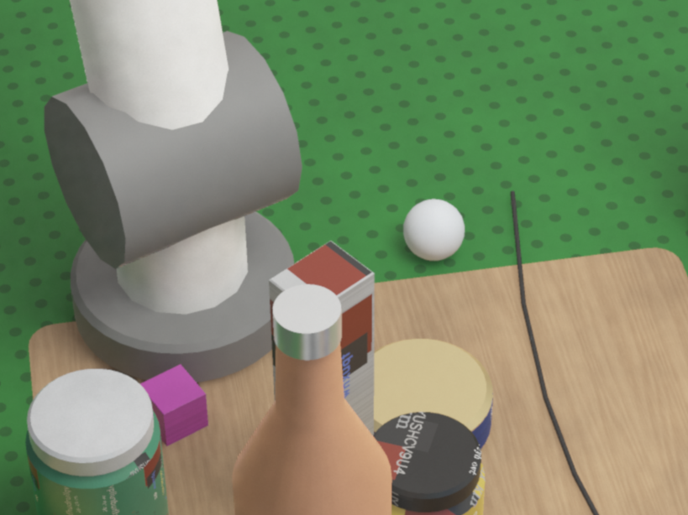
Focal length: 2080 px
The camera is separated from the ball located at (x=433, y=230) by 133.4 centimeters.
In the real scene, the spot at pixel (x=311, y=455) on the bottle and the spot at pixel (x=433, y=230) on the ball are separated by 40.6 centimeters, point to point.
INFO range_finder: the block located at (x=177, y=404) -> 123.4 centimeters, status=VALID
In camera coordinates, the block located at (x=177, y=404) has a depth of 123.4 centimeters.
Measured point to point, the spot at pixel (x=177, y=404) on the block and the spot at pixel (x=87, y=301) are 10.1 centimeters apart.
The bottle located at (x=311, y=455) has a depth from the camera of 94.9 centimeters.
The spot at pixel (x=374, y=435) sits 109.3 centimeters from the camera.
